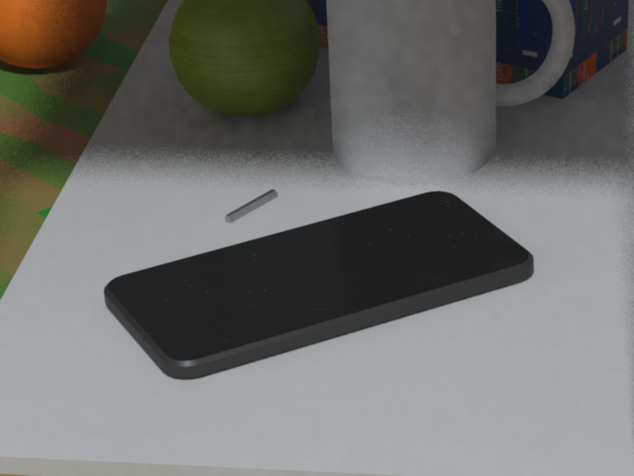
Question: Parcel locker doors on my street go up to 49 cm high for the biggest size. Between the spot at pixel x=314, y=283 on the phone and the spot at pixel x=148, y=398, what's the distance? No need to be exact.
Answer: 9 cm

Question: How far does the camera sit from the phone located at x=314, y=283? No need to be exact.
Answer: 81 cm

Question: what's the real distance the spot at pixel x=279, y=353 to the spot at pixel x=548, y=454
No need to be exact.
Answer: 12 cm

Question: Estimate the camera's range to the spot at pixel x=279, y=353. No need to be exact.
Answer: 78 cm

